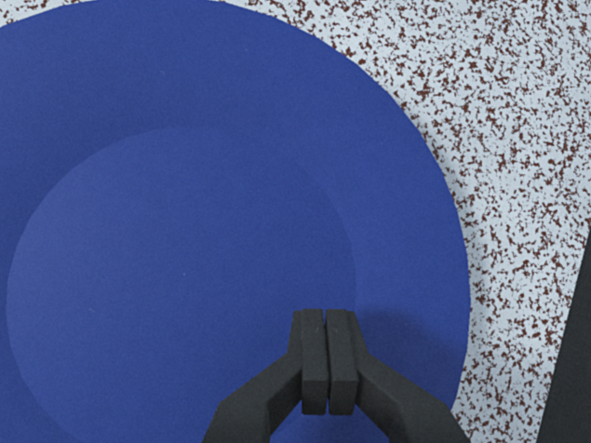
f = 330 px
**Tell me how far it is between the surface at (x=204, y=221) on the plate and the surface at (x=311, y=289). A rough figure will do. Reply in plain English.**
Between the surface at (x=204, y=221) on the plate and the surface at (x=311, y=289), the distance is 5cm.

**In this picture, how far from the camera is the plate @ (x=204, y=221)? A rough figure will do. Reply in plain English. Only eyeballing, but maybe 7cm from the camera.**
The distance from the camera to the plate @ (x=204, y=221) is 14cm.

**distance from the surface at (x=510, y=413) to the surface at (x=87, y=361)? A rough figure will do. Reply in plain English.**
Going straight from the surface at (x=510, y=413) to the surface at (x=87, y=361) covers 20cm.

